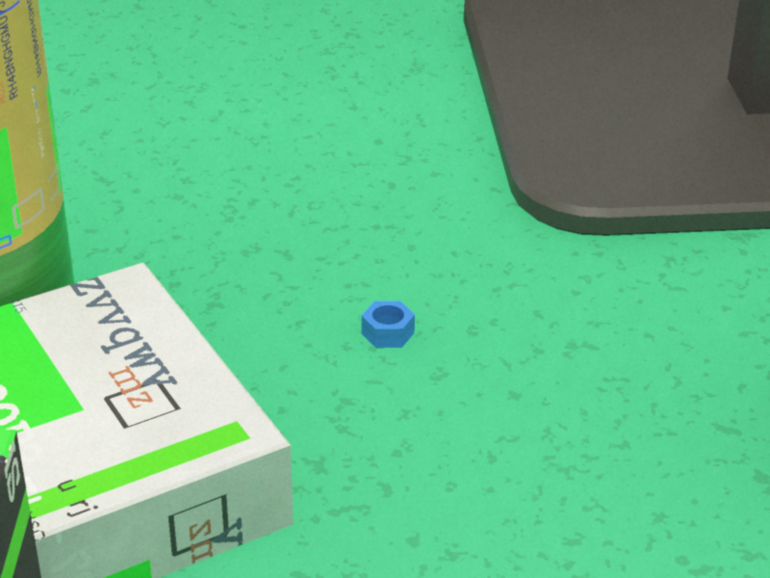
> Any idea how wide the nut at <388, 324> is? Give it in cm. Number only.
1.4
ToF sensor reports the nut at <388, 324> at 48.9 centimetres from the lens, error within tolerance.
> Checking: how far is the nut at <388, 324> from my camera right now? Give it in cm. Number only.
48.9
